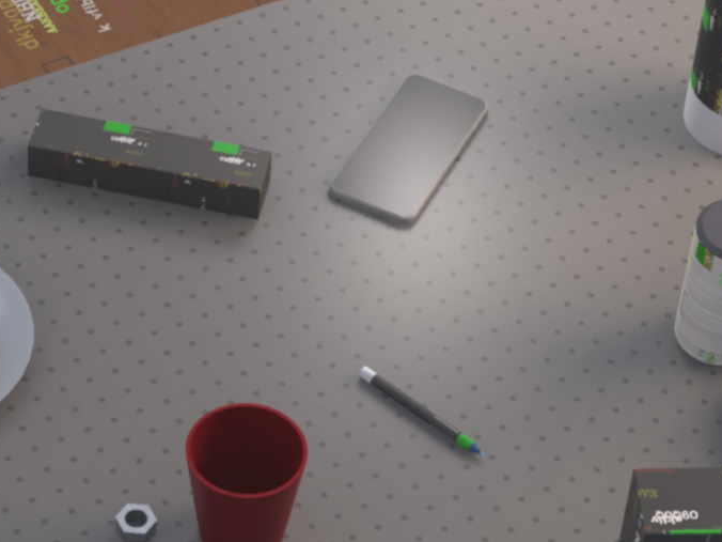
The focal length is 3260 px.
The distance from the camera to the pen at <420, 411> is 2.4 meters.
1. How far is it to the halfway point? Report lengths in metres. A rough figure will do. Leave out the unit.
1.2
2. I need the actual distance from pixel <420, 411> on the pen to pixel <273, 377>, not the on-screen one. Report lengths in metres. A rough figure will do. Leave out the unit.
0.1
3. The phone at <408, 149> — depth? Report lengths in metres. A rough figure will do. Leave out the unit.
2.6
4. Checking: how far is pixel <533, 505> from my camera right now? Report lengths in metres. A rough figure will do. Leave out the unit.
2.4
